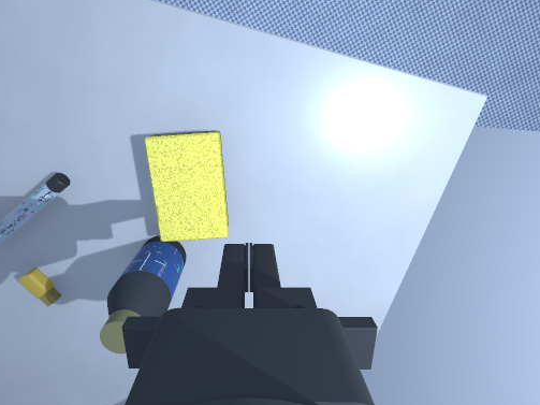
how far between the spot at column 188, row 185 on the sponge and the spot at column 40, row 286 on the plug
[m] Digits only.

0.219

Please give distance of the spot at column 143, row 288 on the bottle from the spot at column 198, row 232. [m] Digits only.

0.076

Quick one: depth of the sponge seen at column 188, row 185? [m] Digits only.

0.27

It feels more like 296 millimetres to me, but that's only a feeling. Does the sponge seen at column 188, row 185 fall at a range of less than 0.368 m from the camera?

Yes.

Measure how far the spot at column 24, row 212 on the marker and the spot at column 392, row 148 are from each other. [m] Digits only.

0.396

